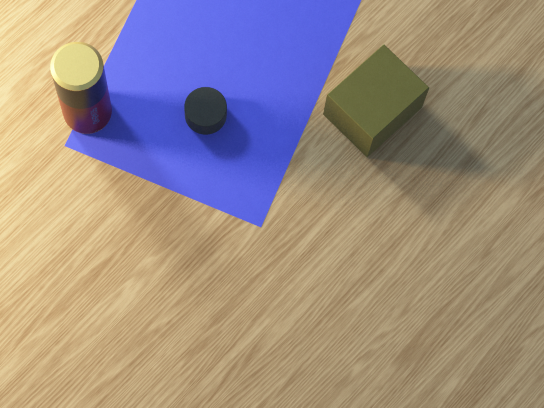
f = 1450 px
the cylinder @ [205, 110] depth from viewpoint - 5.1 ft
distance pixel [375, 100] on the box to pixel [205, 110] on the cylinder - 0.6 ft
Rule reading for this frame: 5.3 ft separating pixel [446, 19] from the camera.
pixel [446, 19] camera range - 5.3 ft
